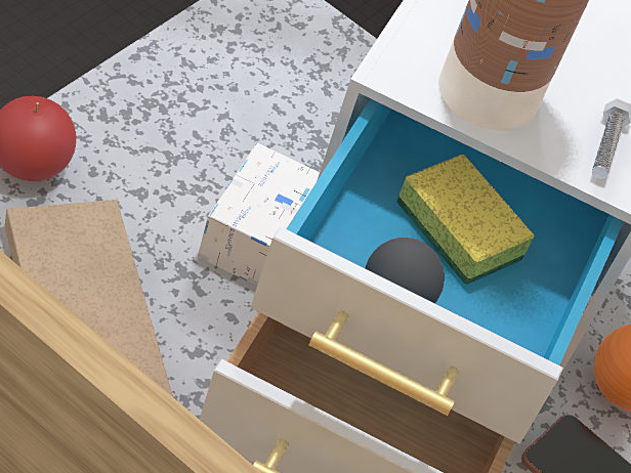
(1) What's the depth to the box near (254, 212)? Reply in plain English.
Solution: Somewhere near 139 cm.
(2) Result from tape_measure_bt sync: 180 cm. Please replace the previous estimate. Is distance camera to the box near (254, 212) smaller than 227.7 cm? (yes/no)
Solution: Yes
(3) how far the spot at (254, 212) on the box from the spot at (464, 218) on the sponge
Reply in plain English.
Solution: I get 31.8 cm.
